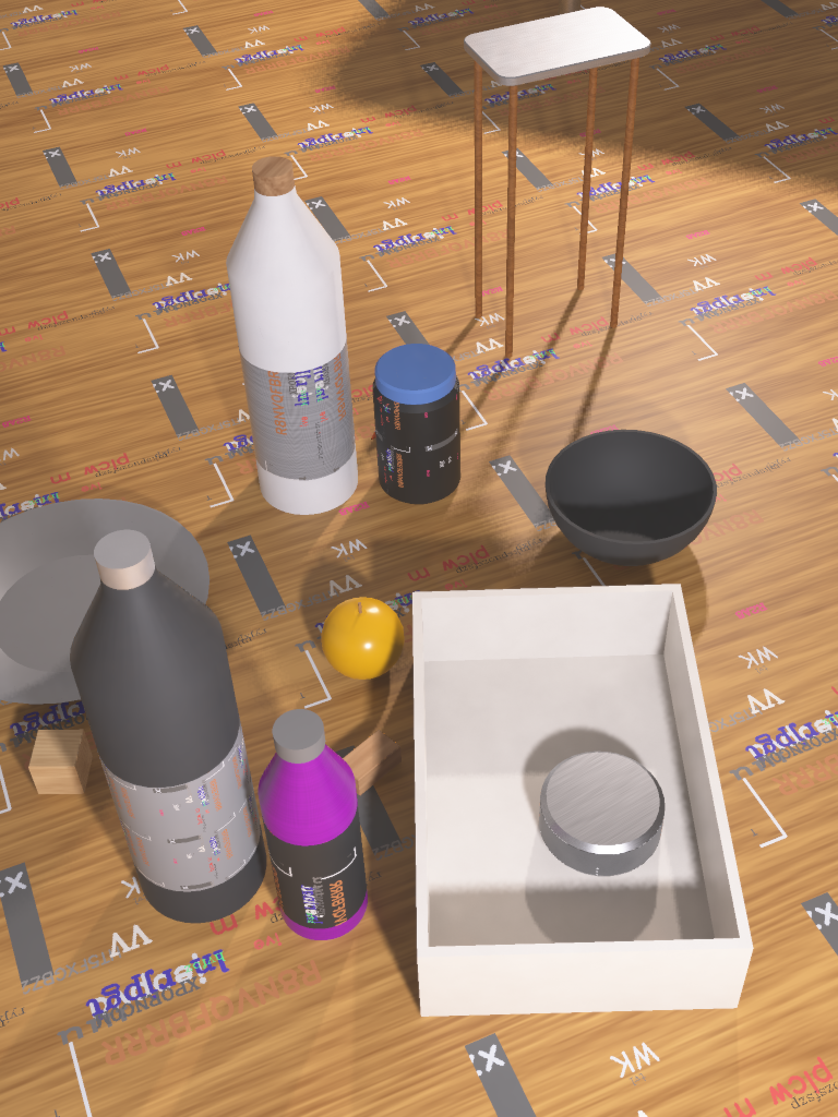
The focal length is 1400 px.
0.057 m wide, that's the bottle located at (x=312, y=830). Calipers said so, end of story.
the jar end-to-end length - 0.137 m.
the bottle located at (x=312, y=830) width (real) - 0.057 m.
